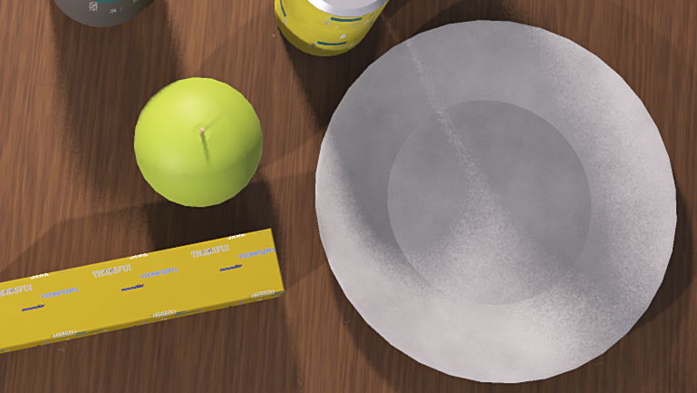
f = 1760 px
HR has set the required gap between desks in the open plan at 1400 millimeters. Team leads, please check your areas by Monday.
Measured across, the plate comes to 233 millimeters.
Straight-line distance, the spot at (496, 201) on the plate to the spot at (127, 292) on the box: 253 millimeters.
